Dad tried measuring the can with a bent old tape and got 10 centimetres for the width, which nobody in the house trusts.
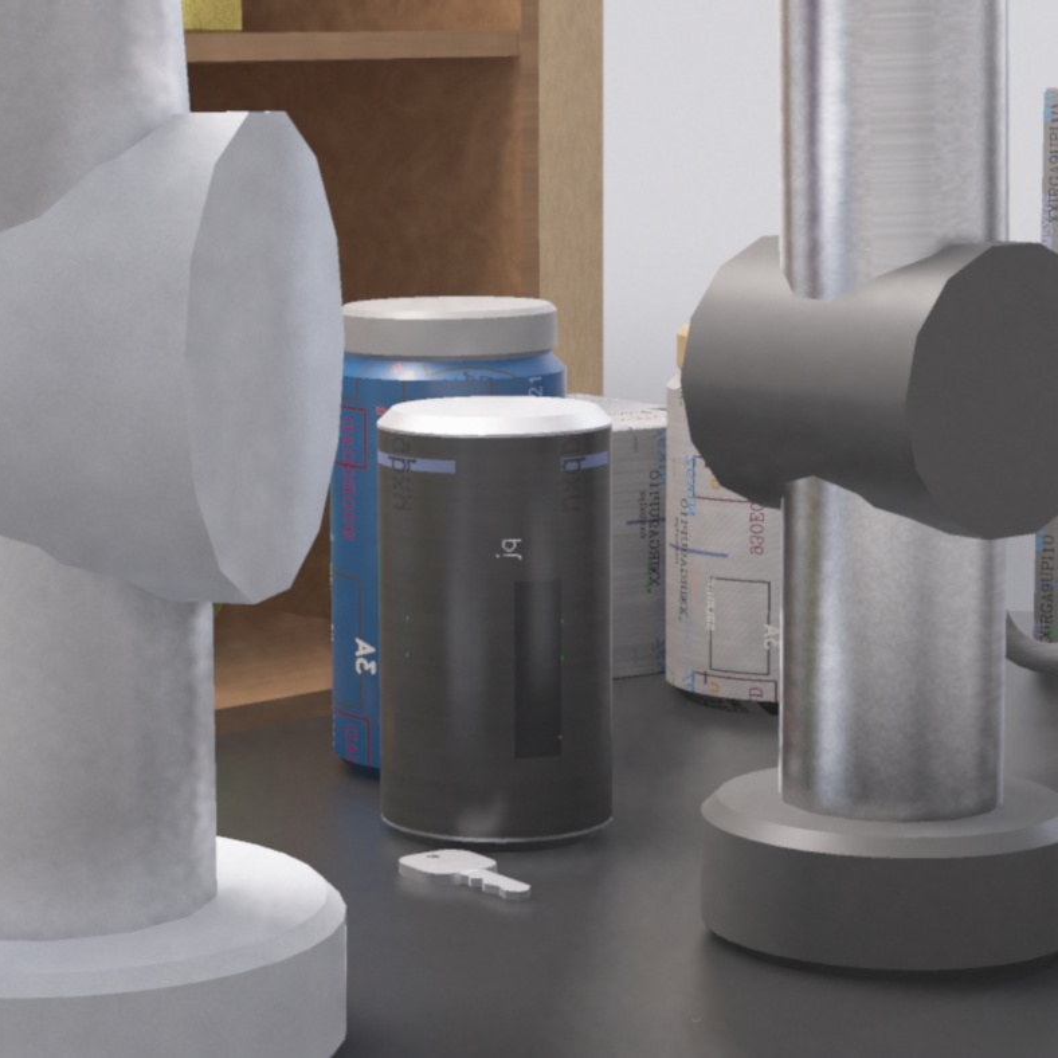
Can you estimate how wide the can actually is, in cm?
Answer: It measures about 6.5cm.
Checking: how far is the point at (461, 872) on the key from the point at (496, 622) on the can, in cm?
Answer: Somewhere around 7.1cm.
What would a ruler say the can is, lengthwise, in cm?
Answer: Maybe 12.7cm.
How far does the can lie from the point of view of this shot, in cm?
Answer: The can sits about 87.4cm away.
